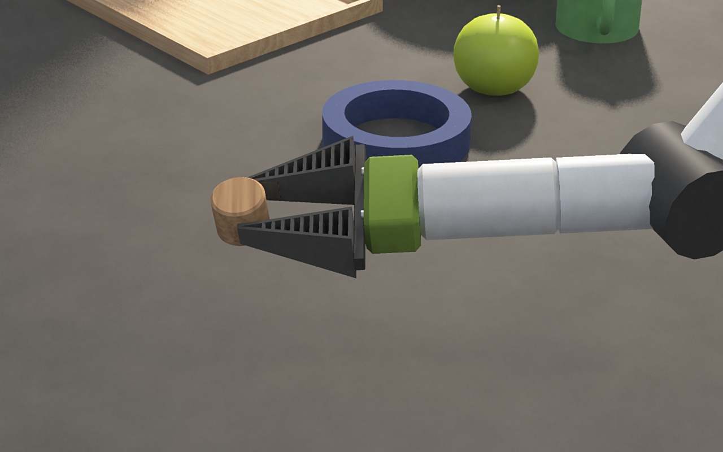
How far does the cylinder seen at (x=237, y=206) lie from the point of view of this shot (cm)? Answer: 91.2 cm
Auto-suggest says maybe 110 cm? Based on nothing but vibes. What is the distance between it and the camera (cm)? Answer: 91.2 cm
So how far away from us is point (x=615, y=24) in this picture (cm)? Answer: 132.9 cm
